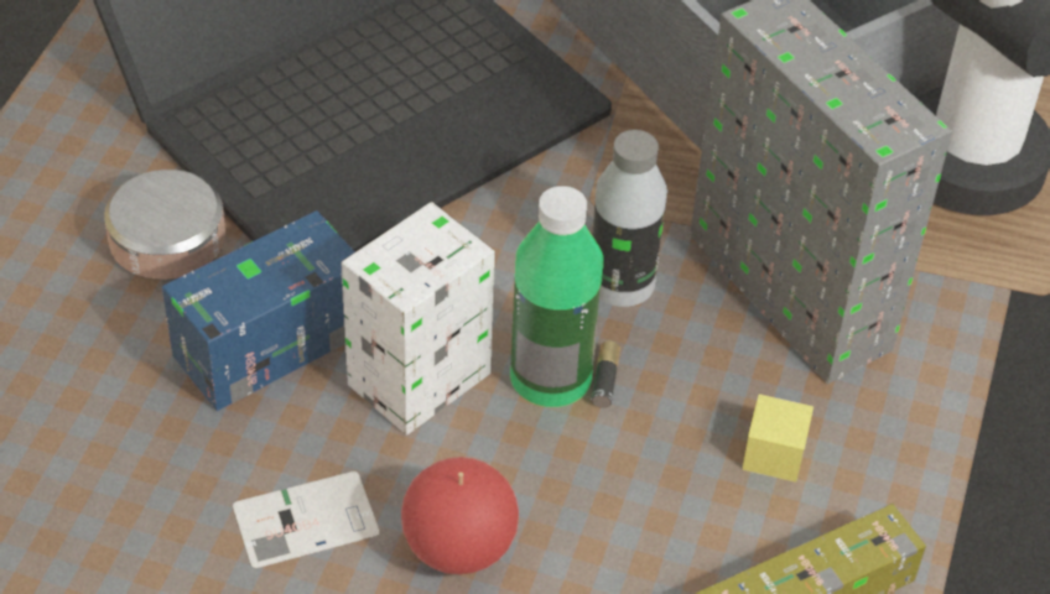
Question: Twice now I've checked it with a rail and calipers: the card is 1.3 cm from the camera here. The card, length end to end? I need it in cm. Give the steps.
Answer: 1.3 cm can't be right, so I'll go by the picture.
Distance ≈ 134.0 cm
Edge pixels: (242, 535), (368, 502)
Apparent size = √((368 − 242)² + (535 − 502)²) = 130 px
Focal length ≈ 2030 px
Actual size = distance × apparent size / focal length = 134.0 × 130 / 2030 = 8.6 cm
